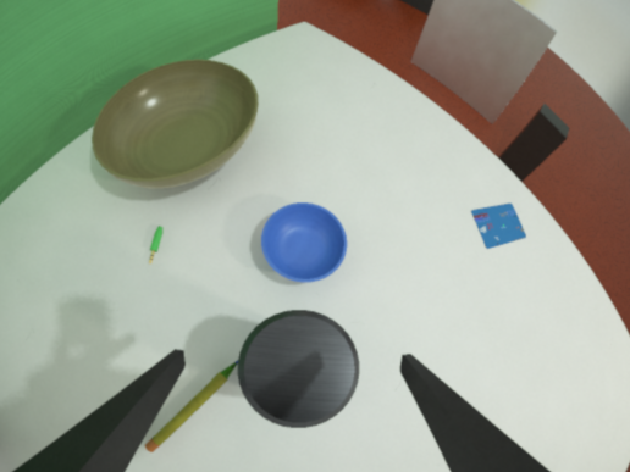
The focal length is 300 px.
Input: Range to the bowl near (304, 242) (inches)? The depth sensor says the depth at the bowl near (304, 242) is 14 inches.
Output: 14 inches
